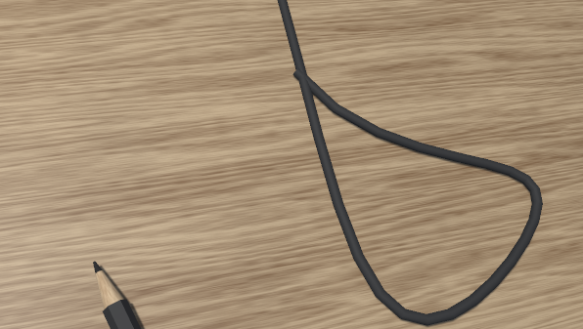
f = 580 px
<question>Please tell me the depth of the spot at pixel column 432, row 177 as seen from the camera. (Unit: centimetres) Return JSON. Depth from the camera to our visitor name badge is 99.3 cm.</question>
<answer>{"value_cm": 28.9}</answer>
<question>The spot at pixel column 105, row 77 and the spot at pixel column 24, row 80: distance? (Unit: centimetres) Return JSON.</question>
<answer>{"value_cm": 3.6}</answer>
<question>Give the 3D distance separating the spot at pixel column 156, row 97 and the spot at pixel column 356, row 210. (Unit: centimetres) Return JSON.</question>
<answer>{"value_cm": 10.9}</answer>
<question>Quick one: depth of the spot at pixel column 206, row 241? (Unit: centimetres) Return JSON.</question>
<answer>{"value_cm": 25}</answer>
